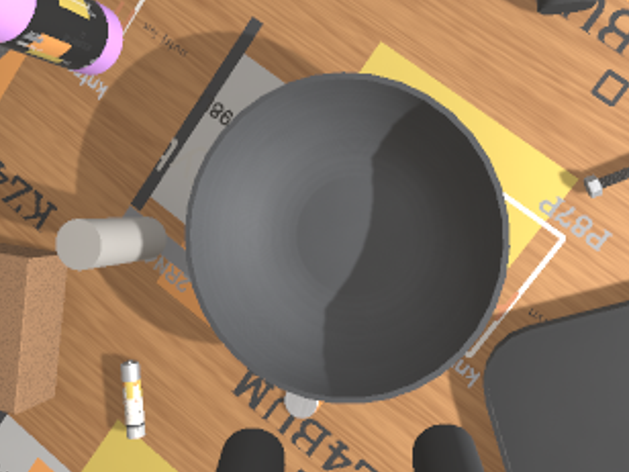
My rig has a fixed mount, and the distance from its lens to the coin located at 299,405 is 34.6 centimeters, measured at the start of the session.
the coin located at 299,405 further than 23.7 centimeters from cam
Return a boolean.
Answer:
True
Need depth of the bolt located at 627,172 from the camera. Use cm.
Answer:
29.3 centimeters.
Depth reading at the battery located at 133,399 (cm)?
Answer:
36.3 centimeters.
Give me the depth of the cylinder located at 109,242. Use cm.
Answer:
30.7 centimeters.
